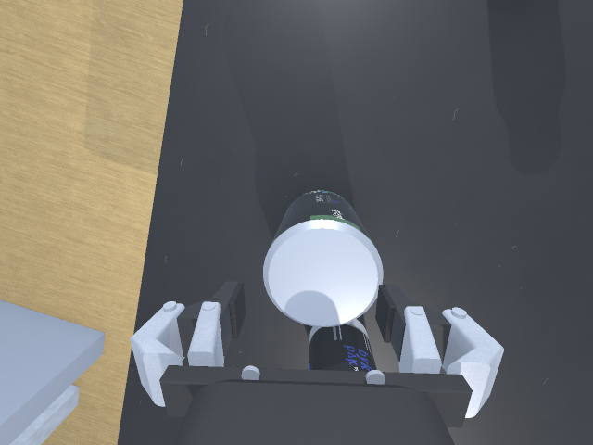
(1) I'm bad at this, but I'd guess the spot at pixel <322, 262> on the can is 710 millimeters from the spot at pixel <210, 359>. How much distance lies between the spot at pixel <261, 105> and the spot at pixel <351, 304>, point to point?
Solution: 185 millimeters
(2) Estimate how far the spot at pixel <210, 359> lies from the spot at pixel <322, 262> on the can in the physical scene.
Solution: 88 millimeters
